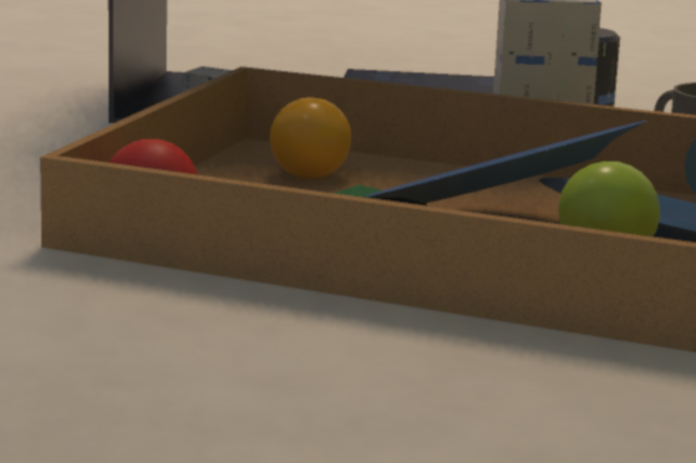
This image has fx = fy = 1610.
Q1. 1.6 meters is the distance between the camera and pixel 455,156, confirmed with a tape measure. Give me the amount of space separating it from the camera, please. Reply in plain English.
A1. Relative to the camera, pixel 455,156 sits at a depth of 1.6 meters.

